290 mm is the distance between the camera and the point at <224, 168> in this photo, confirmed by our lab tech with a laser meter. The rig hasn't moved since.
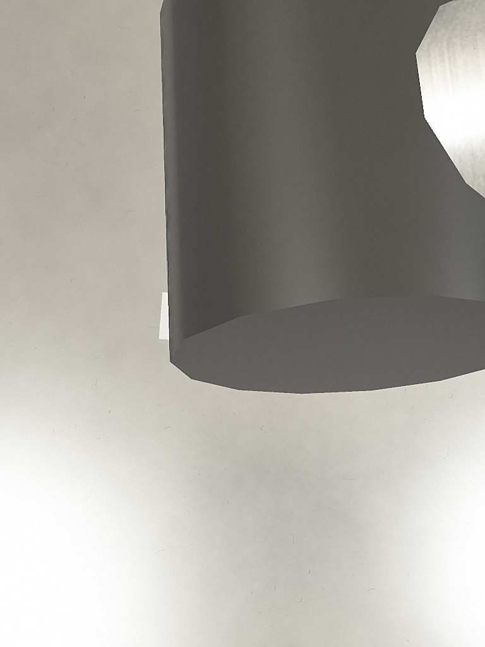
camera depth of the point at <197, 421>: 921 mm
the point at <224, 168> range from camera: 290 mm
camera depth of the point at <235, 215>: 282 mm
